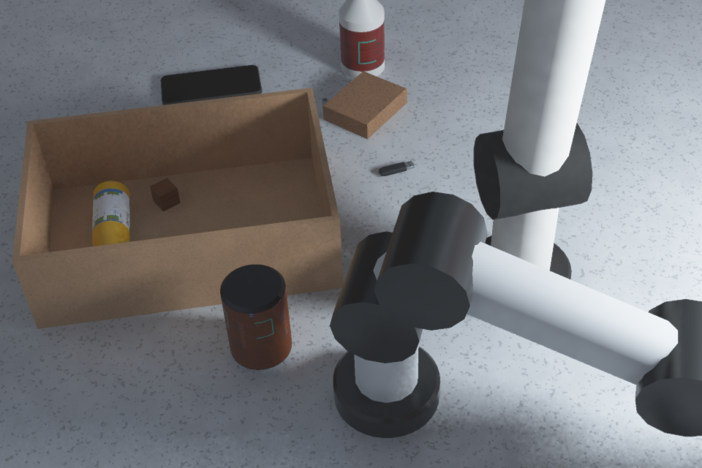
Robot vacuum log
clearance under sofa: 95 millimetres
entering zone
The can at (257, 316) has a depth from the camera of 1153 millimetres.
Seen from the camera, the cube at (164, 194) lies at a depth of 1402 millimetres.
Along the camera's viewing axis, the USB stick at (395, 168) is 1457 millimetres out.
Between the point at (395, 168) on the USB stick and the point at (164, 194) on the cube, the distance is 320 millimetres.
